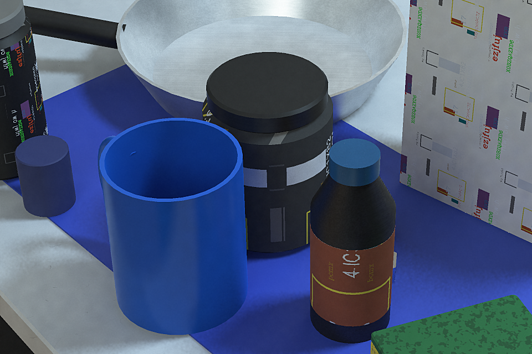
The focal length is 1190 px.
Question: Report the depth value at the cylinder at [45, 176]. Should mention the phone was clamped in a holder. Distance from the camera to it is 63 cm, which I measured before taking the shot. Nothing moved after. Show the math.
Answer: Depth ≈ 63.0 cm (your figure)
So the depth is 63.0 cm.
